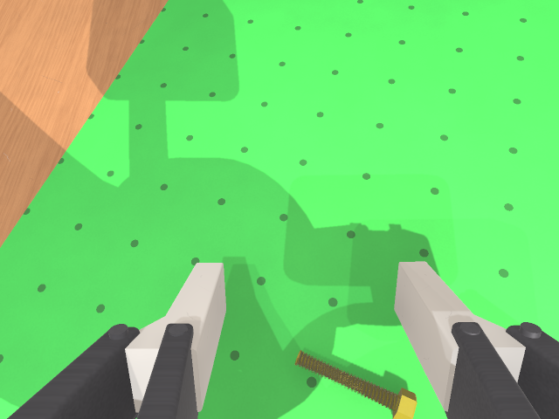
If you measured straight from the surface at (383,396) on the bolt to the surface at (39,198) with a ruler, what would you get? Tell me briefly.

Approximately 0.182 metres.

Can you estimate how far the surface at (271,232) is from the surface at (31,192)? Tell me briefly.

It comes to 0.127 metres.

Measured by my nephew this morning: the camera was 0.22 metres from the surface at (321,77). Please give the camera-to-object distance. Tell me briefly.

It's 0.22 metres away.

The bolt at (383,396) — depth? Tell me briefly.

The camera is 0.136 metres from the bolt at (383,396).

